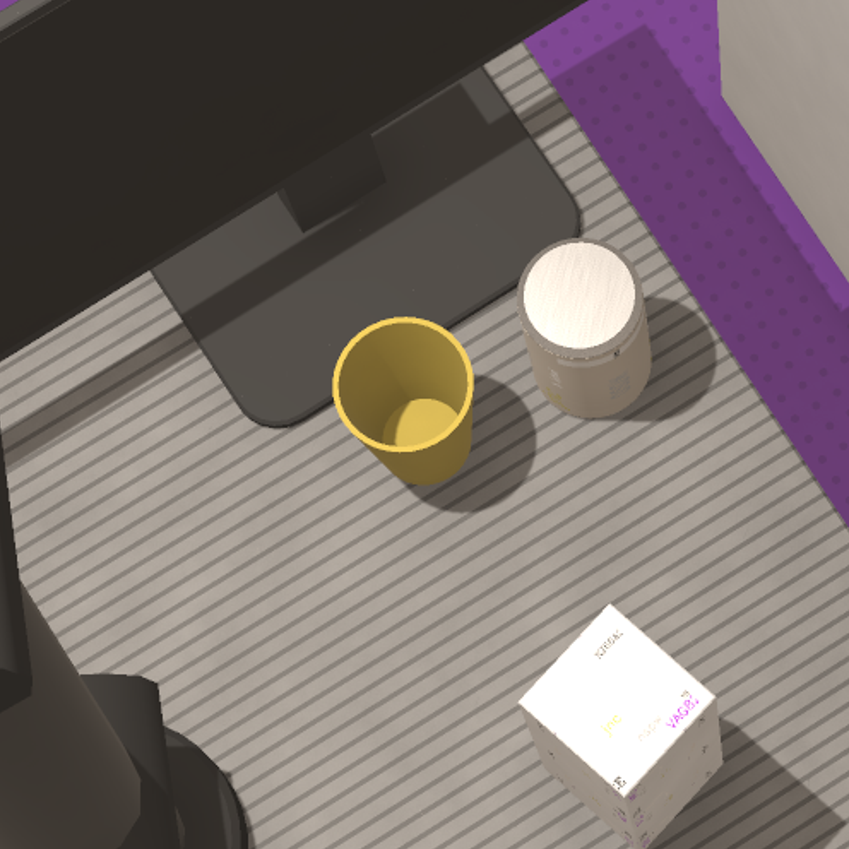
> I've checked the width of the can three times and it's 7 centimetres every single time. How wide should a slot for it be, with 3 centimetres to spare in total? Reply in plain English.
Going by the figure you gave, it's 10 centimetres.
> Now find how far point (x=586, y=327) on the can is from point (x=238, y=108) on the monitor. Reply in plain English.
Straight-line distance, point (x=238, y=108) on the monitor to point (x=586, y=327) on the can: 23 centimetres.
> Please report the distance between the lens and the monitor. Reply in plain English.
Along the camera's viewing axis, the monitor is 180 centimetres out.
